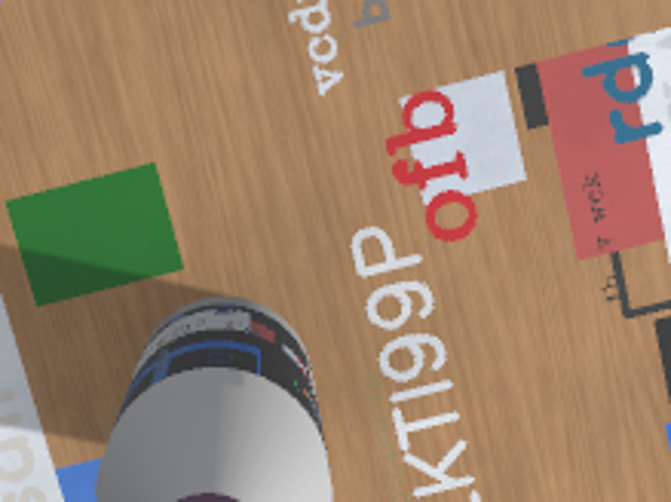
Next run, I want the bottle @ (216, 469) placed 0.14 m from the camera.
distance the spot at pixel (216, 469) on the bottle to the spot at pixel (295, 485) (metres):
0.023
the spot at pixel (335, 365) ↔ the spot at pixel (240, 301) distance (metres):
0.041
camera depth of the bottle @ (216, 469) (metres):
0.29
